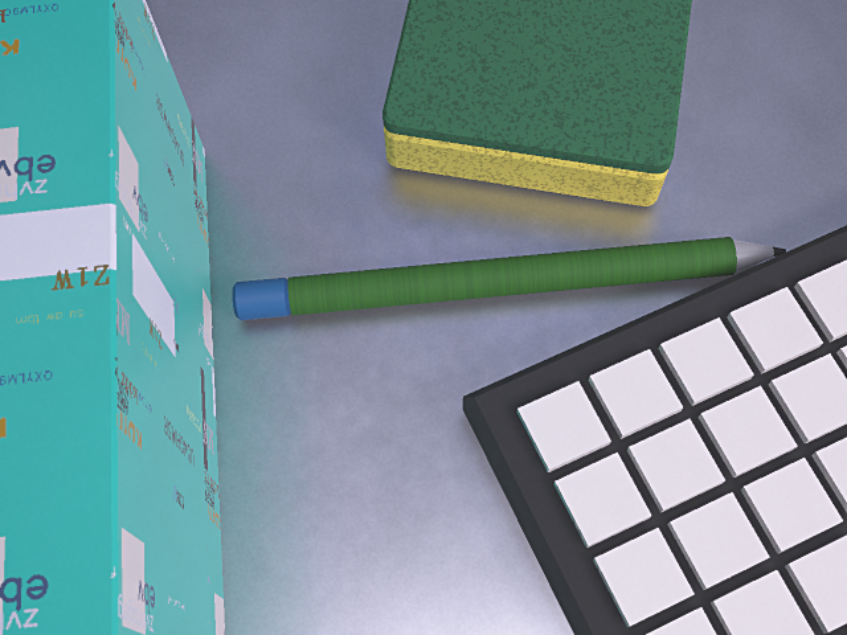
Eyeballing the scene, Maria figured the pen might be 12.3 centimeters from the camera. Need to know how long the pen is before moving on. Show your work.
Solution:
Depth ≈ 27.4 cm
Edges: (234, 301), (784, 251)
Apparent size = √((784 − 234)² + (301 − 251)²) = 552 px
Focal length ≈ 1080 px
Actual size = depth × apparent size / focal length = 27.4 × 552 / 1080 = 14.0 cm
